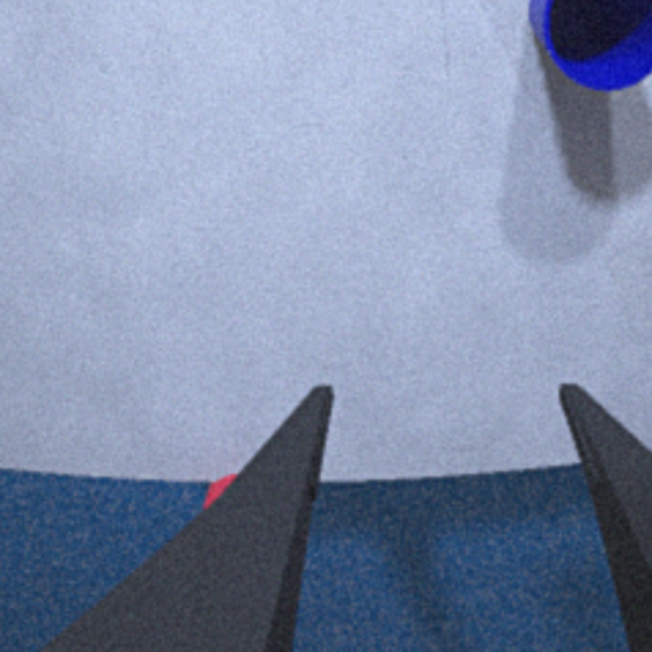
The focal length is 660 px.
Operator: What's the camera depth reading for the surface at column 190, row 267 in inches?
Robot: 19.4 inches
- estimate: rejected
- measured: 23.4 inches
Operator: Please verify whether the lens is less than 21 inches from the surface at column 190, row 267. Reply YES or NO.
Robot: NO
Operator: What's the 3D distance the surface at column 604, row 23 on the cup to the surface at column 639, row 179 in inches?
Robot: 5.6 inches
